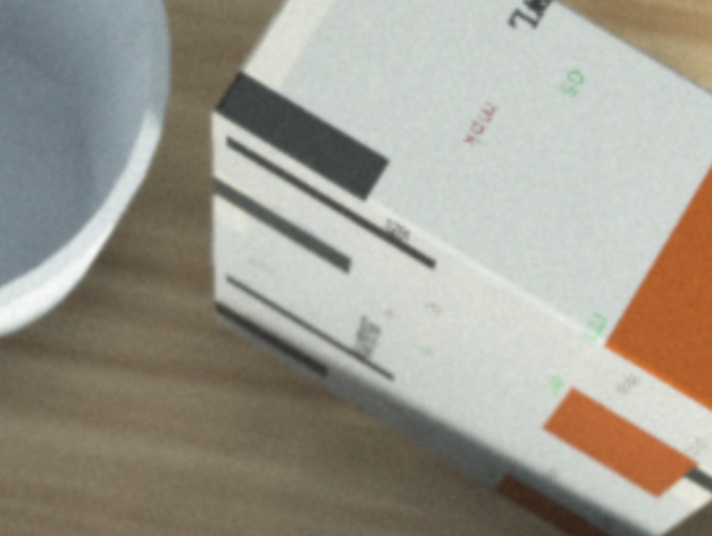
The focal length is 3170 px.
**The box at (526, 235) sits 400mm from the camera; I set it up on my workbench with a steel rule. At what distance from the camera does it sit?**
400mm

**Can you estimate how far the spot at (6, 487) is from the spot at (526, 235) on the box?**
181mm

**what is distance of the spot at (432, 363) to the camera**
478mm

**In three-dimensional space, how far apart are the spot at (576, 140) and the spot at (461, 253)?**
21mm

